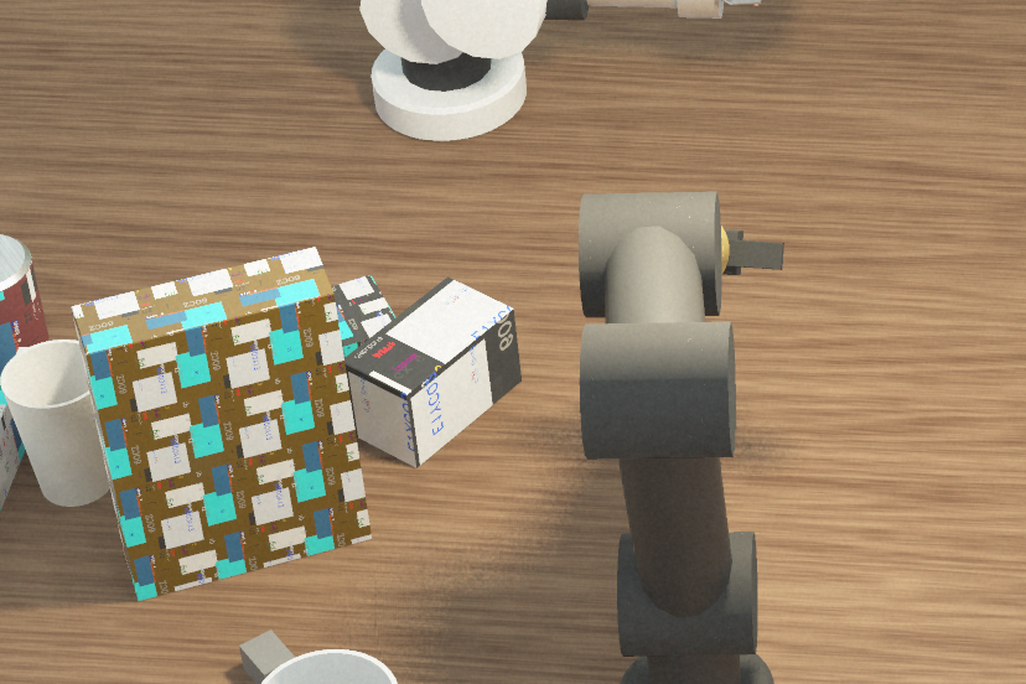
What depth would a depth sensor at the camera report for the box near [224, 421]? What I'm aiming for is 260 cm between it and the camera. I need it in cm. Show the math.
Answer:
Actual size ≈ 17.3 cm
Opposite edges: (103, 453), (349, 394)
Apparent size = √((349 − 103)² + (453 − 394)²) = 253 px
Focal length ≈ 3540 px
Distance = focal length × actual size / apparent size = 3540 × 17.3 / 253 = 242.1 cm
